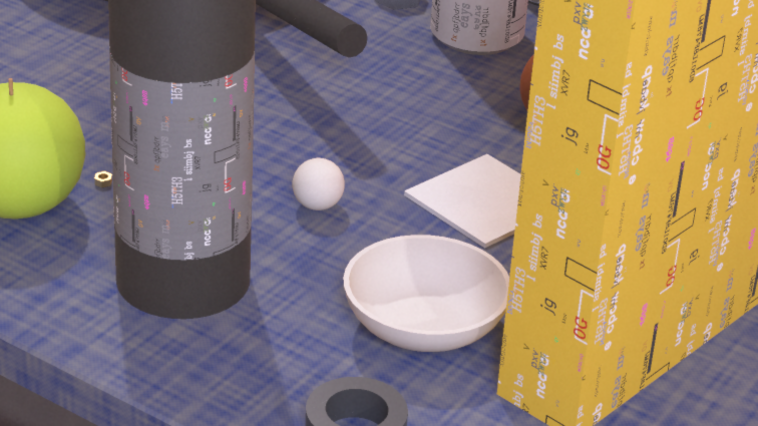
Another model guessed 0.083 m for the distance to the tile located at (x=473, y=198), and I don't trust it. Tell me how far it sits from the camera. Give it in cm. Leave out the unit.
116.7
